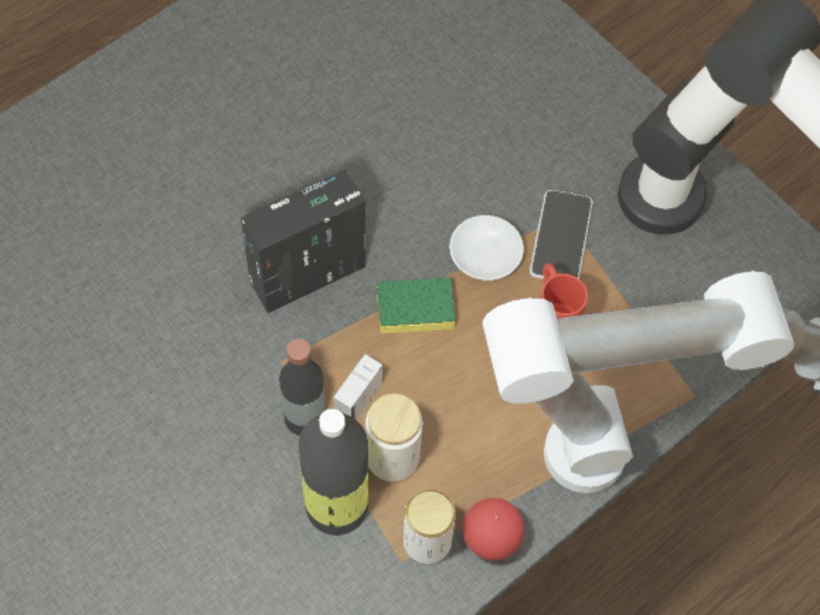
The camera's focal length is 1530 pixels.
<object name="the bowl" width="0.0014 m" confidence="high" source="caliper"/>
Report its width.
0.0014 m can't be right. It looks like about 0.11 m.
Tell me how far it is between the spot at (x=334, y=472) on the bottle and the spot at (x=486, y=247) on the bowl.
0.55 m.
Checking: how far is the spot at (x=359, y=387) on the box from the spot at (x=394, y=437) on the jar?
0.14 m.
